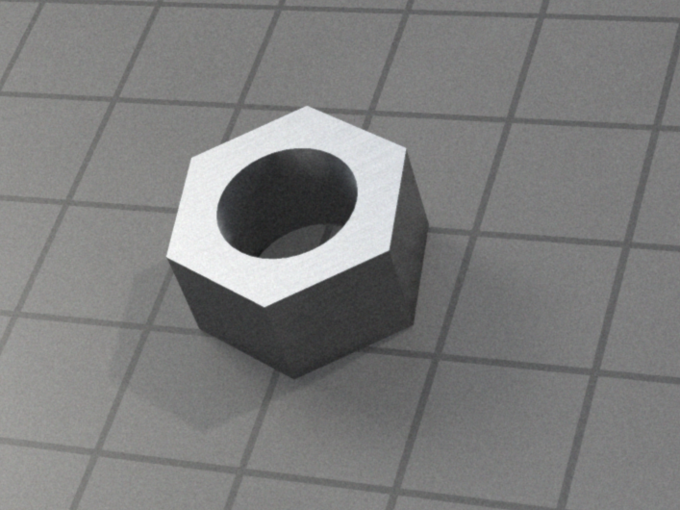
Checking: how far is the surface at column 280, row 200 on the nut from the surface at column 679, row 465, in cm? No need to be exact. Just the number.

9

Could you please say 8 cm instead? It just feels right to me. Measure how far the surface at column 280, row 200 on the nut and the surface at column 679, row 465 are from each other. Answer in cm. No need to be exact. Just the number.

9

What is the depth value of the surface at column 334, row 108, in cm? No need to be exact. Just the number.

39

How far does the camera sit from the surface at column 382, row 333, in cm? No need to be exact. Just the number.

35

